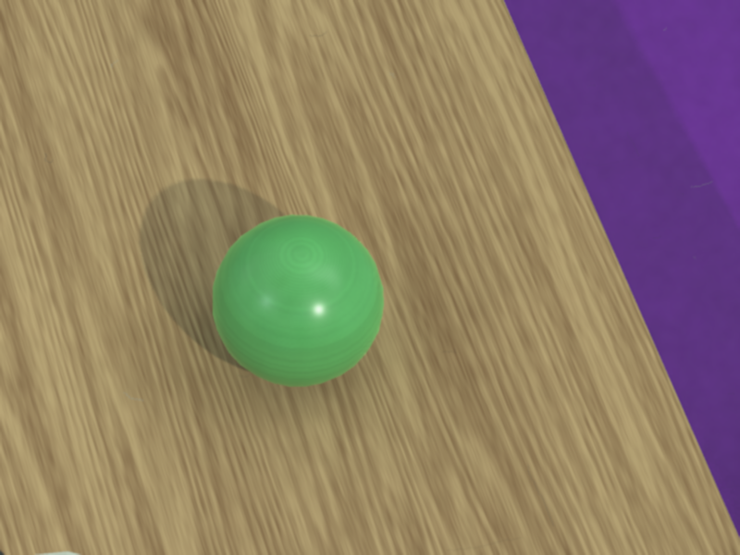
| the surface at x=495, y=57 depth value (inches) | 38.8 |
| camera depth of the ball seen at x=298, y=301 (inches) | 33.9 |
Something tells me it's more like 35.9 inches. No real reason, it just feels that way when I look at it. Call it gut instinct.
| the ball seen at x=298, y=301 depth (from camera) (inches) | 33.9 |
